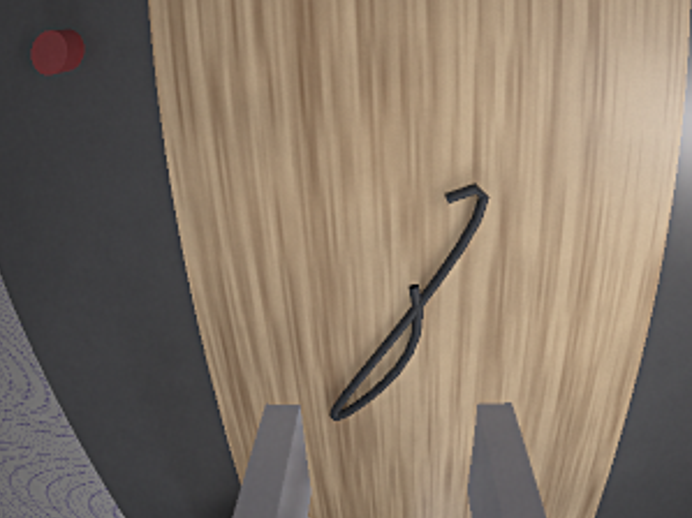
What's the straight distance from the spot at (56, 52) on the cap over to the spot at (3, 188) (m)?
0.086 m.
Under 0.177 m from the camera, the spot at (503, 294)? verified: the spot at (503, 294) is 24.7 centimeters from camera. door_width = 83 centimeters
No.
